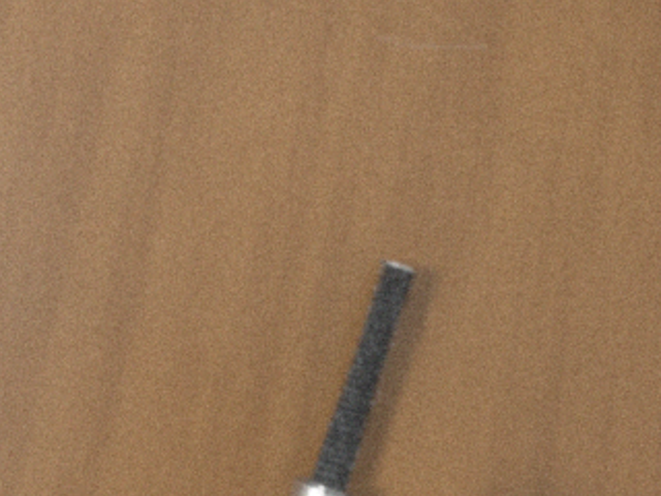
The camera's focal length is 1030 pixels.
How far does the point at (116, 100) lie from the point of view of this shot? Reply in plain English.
That's 20 cm.

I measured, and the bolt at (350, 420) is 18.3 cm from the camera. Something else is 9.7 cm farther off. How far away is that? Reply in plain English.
That comes to 28 cm.

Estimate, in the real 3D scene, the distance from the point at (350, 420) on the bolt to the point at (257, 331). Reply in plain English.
It comes to 2.3 cm.

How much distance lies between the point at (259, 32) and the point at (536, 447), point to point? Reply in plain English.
9.2 cm

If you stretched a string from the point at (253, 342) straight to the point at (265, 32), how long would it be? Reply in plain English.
I get 5.8 cm.

